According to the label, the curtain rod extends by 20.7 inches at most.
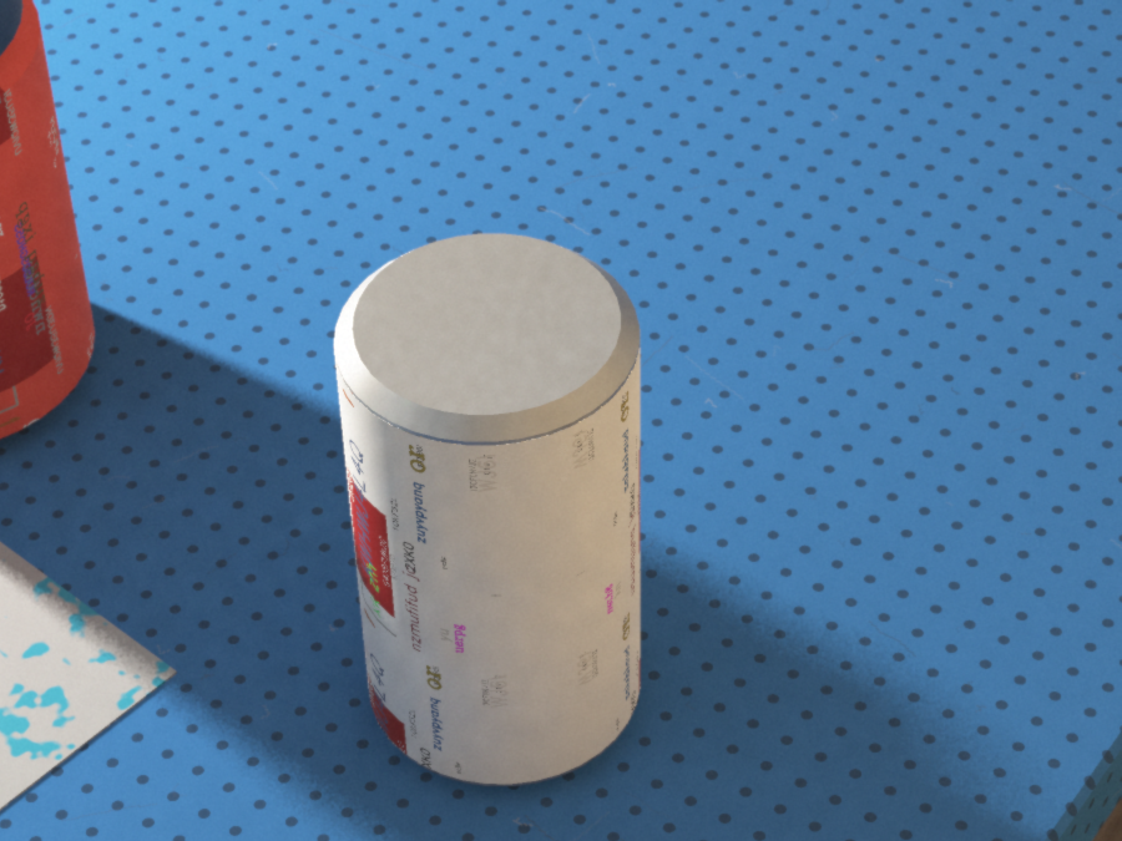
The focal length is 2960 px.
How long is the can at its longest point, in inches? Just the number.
5.2
